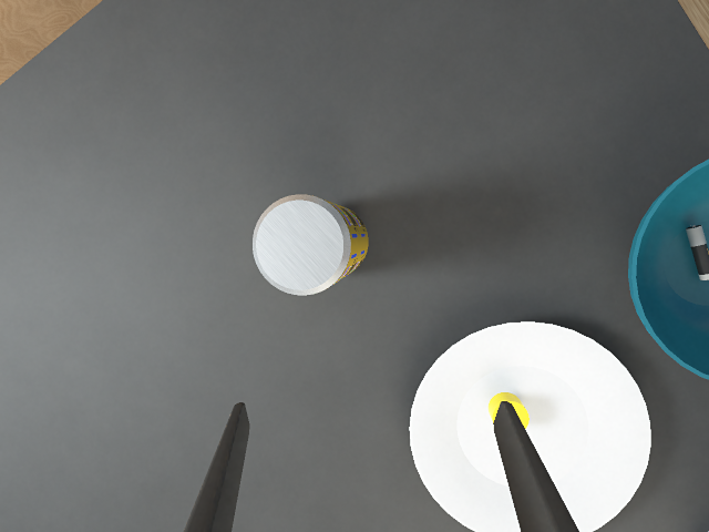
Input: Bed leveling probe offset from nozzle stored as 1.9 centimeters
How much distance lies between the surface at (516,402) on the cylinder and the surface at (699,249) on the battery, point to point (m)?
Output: 0.19
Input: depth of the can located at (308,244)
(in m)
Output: 0.278
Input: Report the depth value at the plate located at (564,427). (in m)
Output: 0.381
